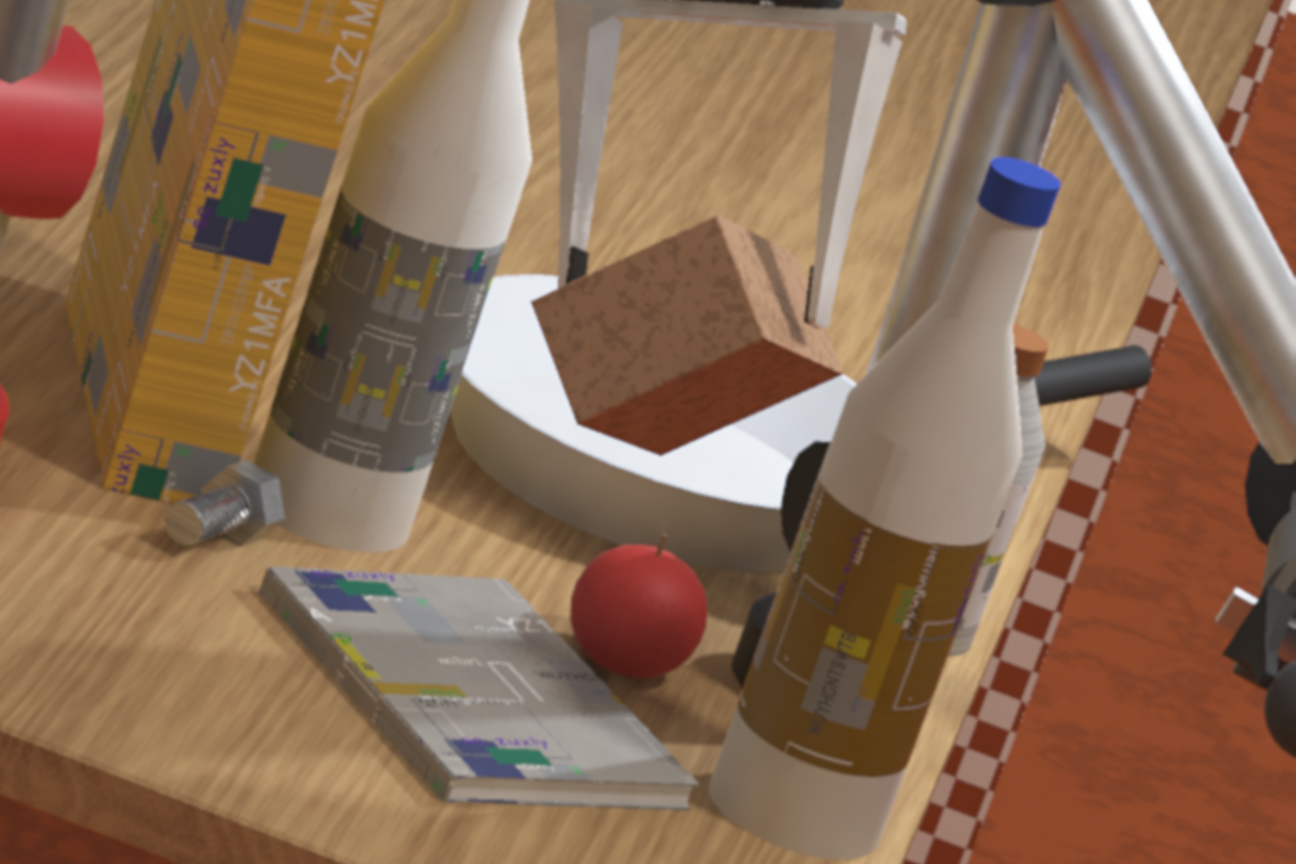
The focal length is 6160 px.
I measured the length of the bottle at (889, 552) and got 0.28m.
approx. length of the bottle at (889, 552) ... 0.28m
